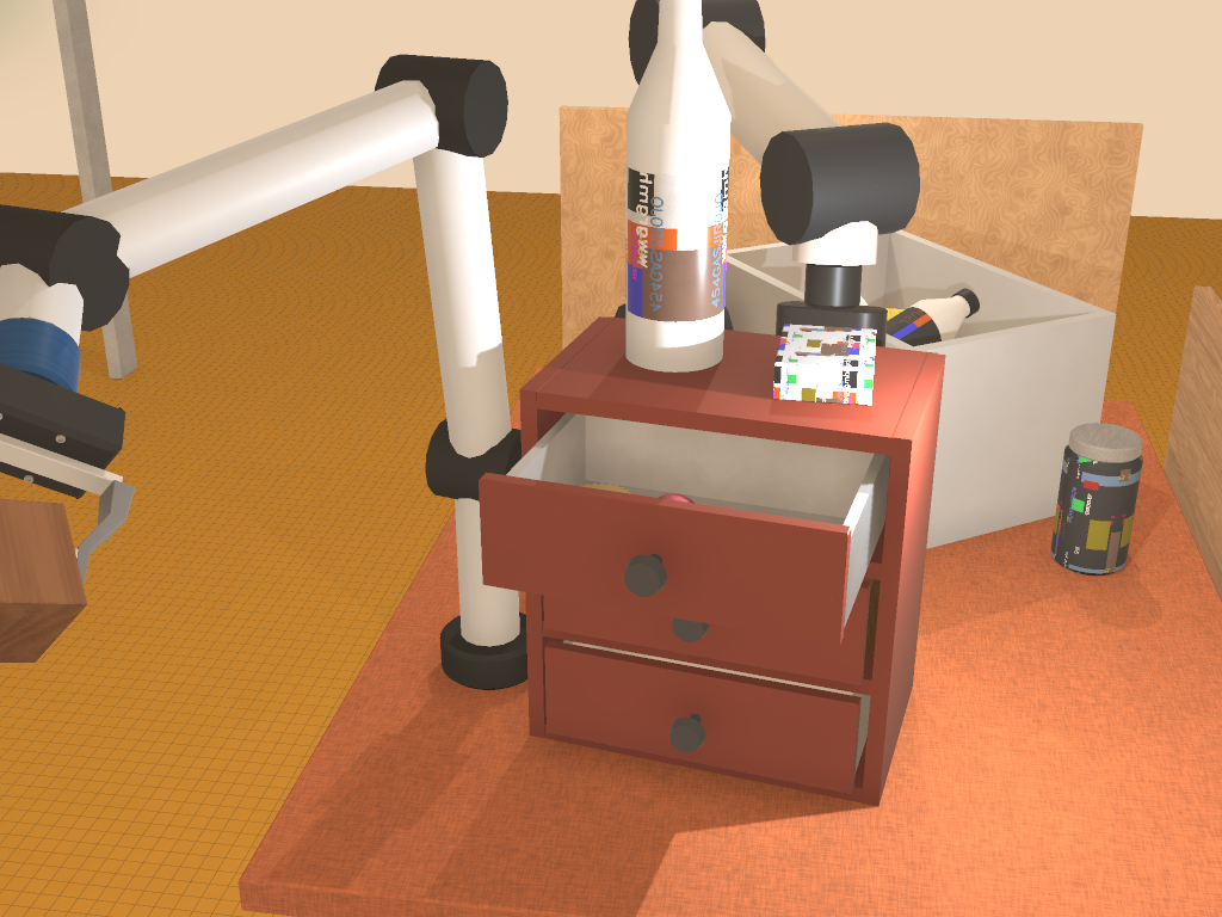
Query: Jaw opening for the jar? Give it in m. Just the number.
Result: 0.072
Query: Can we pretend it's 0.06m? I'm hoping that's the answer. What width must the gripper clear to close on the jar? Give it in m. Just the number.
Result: 0.072
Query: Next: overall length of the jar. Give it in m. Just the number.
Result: 0.149
